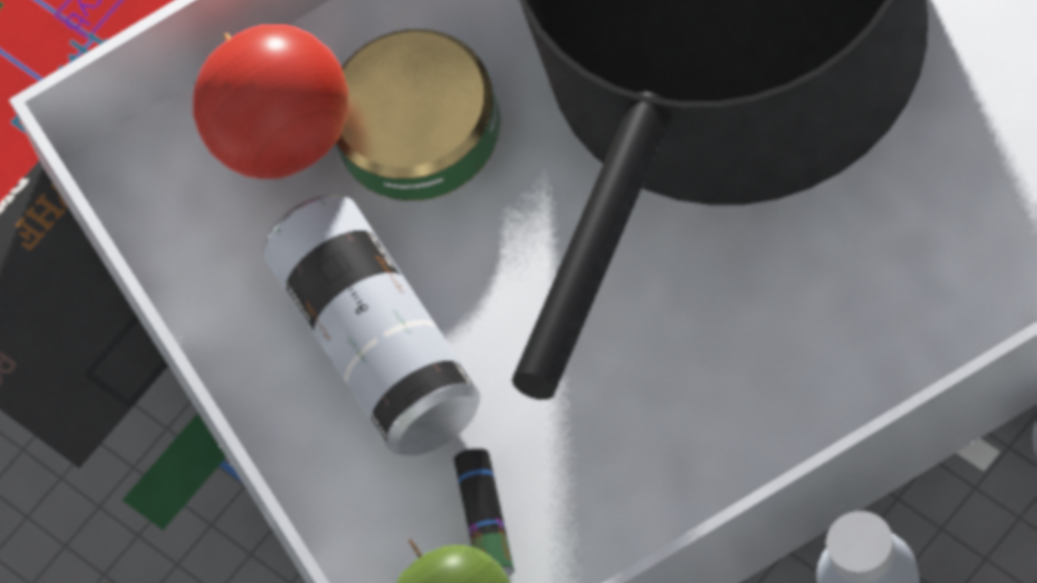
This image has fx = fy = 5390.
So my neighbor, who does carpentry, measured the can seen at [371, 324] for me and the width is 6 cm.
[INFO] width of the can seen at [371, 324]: 6 cm.
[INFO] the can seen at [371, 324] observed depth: 308 cm.
